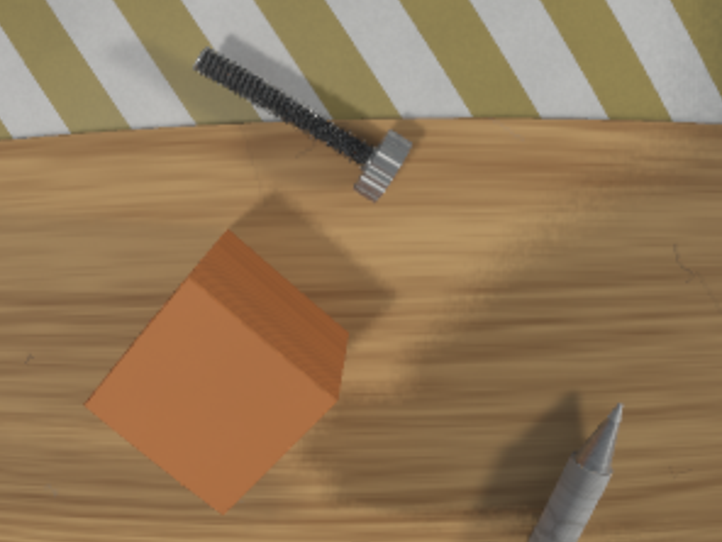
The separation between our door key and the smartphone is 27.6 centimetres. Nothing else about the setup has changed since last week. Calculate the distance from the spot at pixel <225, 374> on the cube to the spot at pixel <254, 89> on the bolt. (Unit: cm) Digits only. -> 4.6
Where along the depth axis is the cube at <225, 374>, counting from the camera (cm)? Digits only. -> 12.1
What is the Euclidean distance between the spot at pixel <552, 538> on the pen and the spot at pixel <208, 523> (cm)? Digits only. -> 7.1
